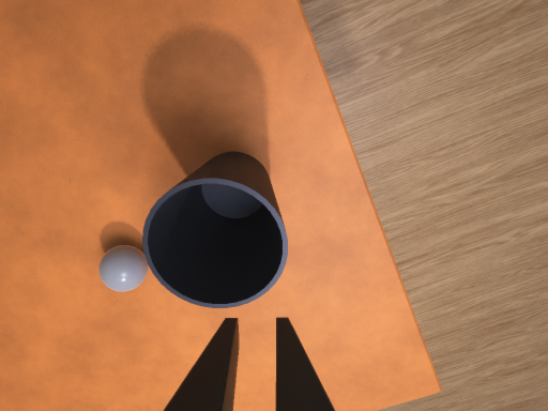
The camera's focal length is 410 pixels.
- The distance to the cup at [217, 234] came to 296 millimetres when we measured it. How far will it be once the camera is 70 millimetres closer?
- 226 millimetres
